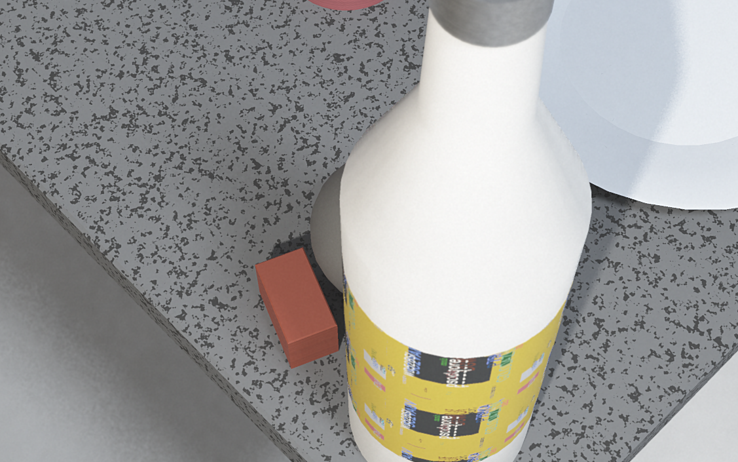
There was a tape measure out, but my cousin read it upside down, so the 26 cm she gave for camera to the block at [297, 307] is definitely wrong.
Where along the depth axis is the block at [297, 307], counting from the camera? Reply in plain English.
The block at [297, 307] sits about 56.6 cm away.
